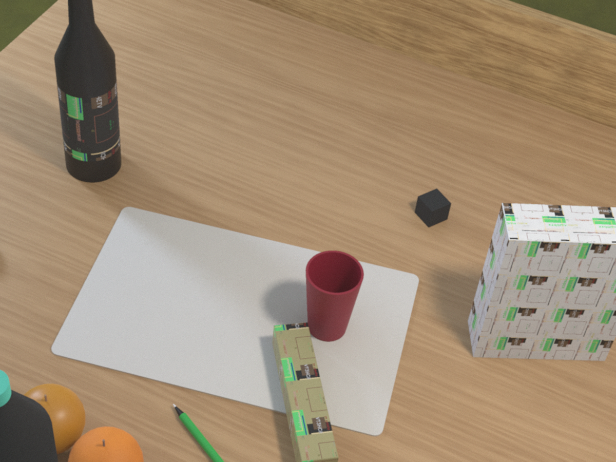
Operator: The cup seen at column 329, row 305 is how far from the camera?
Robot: 1.324 metres
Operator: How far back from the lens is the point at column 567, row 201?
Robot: 1.59 metres
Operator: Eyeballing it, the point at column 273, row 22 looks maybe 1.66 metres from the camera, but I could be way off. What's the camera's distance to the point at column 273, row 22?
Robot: 1.82 metres
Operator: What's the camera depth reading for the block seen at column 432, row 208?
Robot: 1.515 metres
